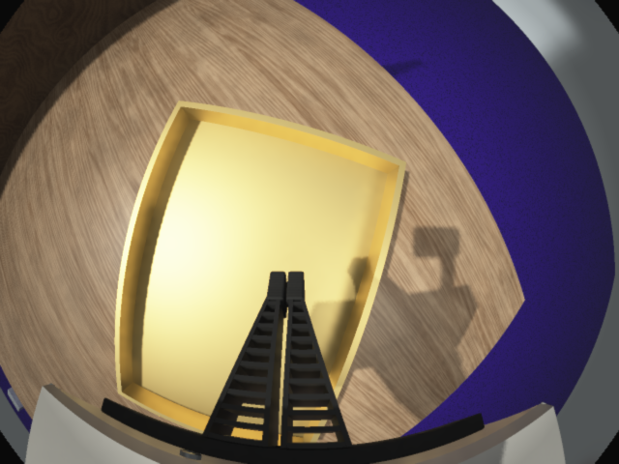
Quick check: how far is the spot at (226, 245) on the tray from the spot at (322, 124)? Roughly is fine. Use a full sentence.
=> Going straight from the spot at (226, 245) on the tray to the spot at (322, 124) covers 14 centimetres.
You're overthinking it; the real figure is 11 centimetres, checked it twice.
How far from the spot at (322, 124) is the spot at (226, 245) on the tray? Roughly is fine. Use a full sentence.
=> The 3D distance between the spot at (226, 245) on the tray and the spot at (322, 124) comes to 11 centimetres.
